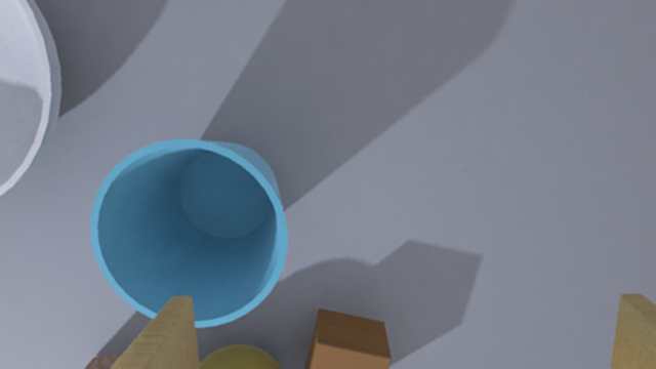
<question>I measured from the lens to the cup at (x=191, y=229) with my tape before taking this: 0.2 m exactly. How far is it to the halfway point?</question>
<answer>0.1 m</answer>
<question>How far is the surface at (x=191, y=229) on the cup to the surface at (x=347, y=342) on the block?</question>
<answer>0.08 m</answer>
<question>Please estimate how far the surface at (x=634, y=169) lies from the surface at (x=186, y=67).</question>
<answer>0.18 m</answer>
